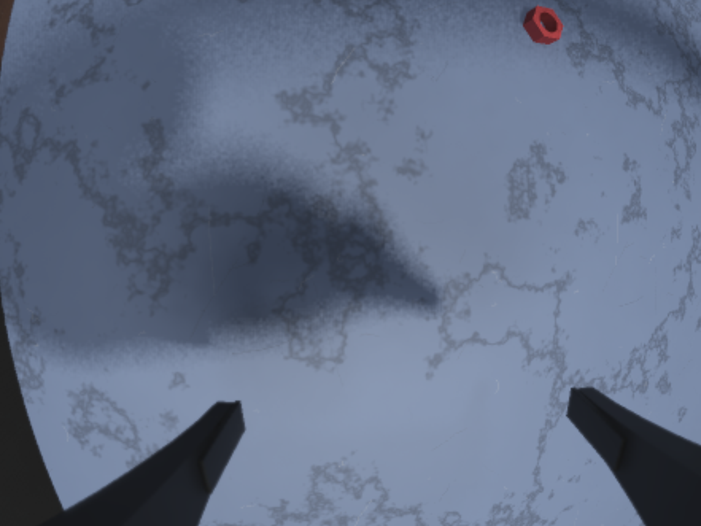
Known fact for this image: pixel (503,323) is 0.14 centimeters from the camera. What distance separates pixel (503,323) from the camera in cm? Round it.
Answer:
That 0.14 centimeters doesn't fit this picture. I'd estimate 20 centimeters.
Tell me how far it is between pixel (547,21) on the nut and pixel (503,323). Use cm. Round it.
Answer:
17 centimeters
